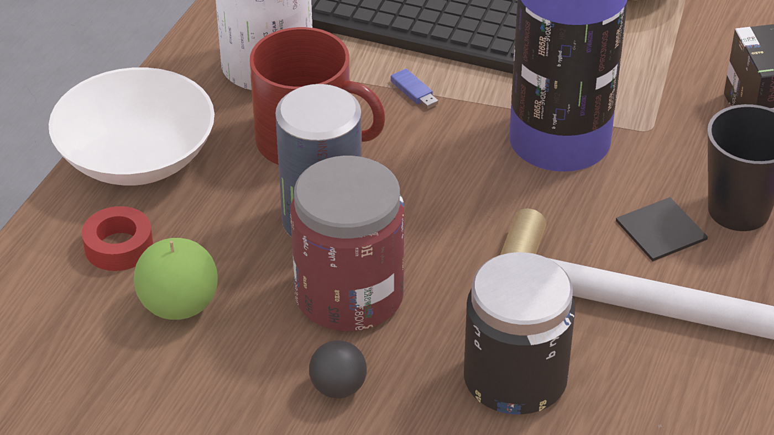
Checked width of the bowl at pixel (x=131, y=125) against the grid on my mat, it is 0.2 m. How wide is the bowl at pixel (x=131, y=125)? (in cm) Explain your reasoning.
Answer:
Physical span ≈ 20.0 cm, as given
Answer: 20.0 cm
